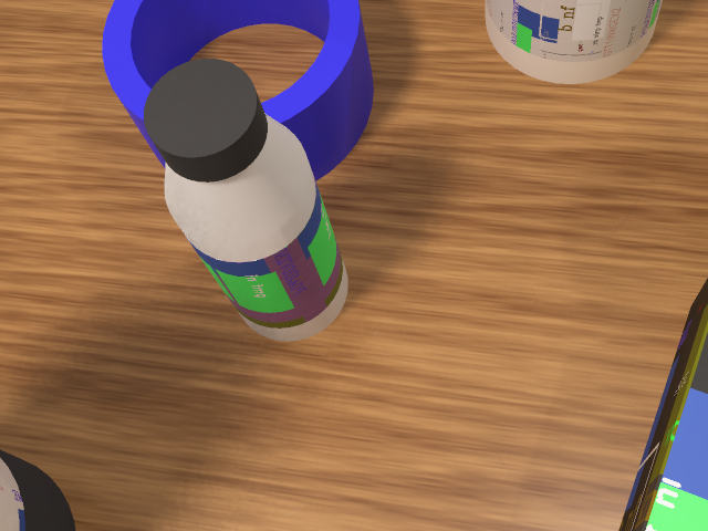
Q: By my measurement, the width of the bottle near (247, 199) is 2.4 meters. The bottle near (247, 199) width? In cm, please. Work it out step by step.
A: 2.4 meters can't be right, so I'll go by the picture.
Depth ≈ 26.7 cm
Opposite edges: (188, 240), (307, 159)
Size in the image = √((307 - 188)² + (240 - 159)²) = 144 px
Focal length ≈ 920 px
Actual size = depth × size in the image / focal length = 26.7 × 144 / 920 = 4.2 cm
